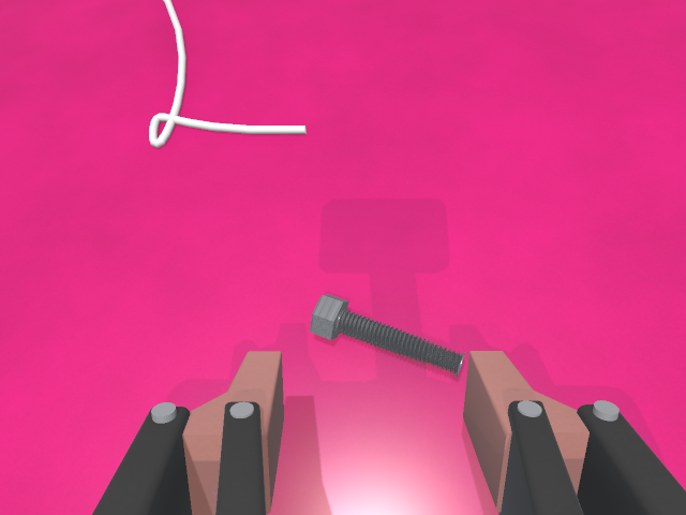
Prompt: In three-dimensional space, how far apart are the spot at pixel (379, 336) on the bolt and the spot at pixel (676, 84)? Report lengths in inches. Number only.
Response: 6.7

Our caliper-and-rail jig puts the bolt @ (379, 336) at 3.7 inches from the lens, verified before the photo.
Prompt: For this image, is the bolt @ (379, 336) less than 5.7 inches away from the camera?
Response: Yes.

